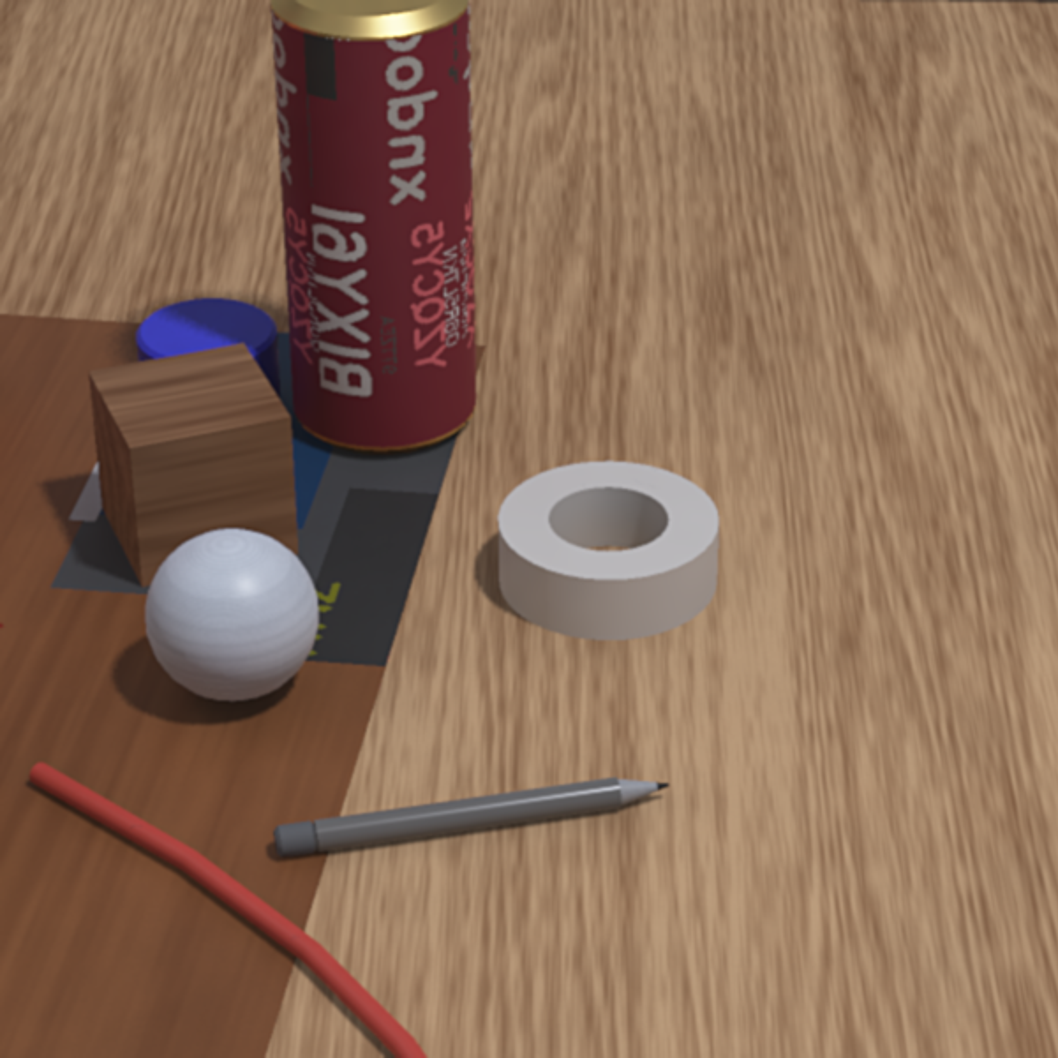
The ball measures 4.2 centimetres across.
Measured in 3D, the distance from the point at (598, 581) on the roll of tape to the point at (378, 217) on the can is 12.2 centimetres.
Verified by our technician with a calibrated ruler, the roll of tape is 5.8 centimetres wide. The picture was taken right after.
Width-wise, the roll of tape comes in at 5.8 centimetres.
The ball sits 74.6 centimetres from the camera.
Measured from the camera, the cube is 80.1 centimetres away.
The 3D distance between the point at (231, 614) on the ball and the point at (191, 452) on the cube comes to 7.2 centimetres.
